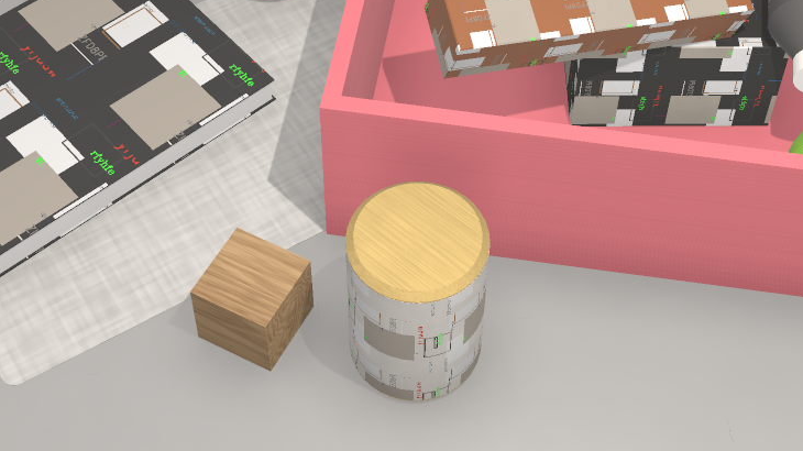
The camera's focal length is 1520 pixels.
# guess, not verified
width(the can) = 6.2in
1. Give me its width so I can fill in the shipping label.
Maybe 2.8in.
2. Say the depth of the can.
Roughly 29.7in.
